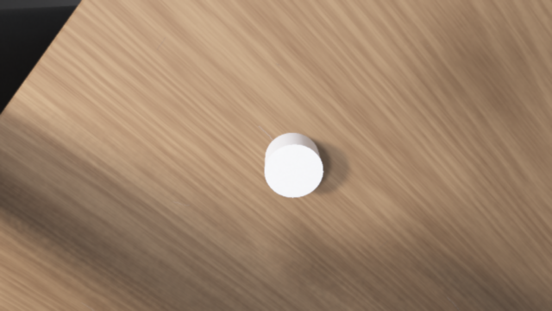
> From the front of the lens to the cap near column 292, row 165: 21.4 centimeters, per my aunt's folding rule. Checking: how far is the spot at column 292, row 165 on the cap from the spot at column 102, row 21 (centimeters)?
13.1 centimetres
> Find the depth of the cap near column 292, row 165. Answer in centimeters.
21.4 centimetres
